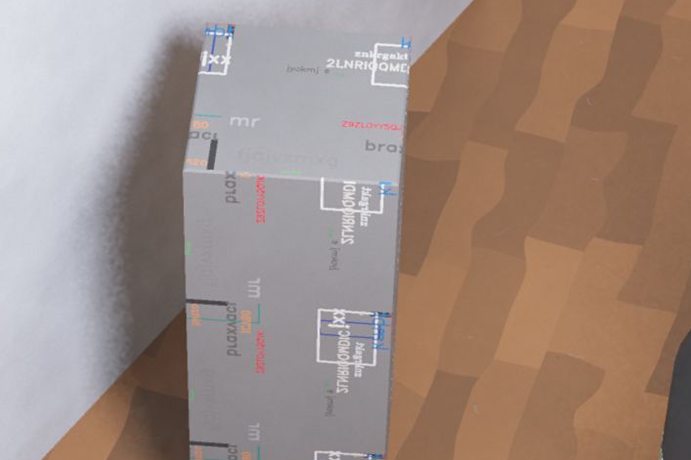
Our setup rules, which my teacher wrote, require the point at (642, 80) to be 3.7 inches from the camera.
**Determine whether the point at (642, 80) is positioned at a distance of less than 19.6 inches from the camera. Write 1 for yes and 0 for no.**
0

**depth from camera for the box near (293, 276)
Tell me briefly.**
Around 39.4 inches.

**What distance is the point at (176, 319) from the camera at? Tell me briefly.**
46.5 inches.

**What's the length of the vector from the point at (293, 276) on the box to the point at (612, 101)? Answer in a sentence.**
The distance is about 12.4 inches.

